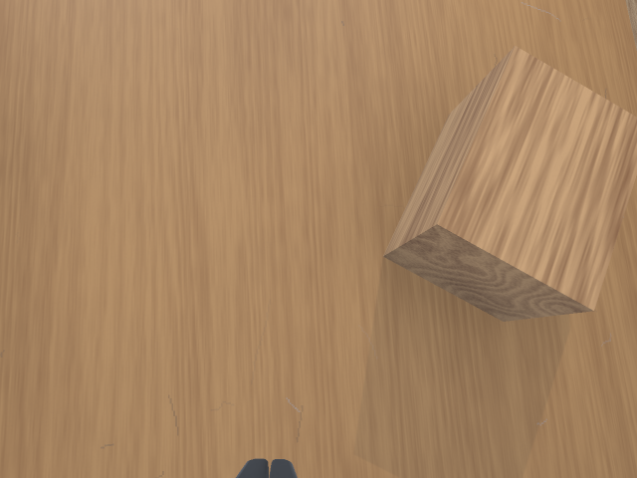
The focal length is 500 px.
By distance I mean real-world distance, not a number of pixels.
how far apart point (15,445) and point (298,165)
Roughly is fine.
14 cm.

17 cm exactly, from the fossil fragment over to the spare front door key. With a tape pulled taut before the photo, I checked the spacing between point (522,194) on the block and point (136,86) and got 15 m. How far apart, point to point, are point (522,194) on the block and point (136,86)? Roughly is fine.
It looks closer to 15 cm, so I'd double-check that 15 m.

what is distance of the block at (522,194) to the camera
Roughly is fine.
17 cm.

